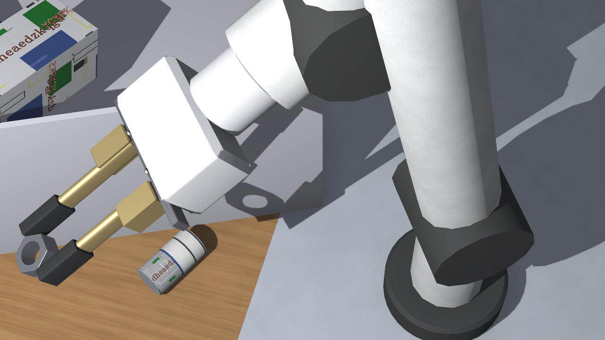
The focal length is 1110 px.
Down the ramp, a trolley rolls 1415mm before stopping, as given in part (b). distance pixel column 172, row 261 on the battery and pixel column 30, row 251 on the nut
roughly 296mm

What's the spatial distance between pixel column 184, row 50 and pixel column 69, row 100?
About 135mm.

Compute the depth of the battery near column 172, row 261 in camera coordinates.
Depth: 1050mm.

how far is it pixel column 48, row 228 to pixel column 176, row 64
148mm

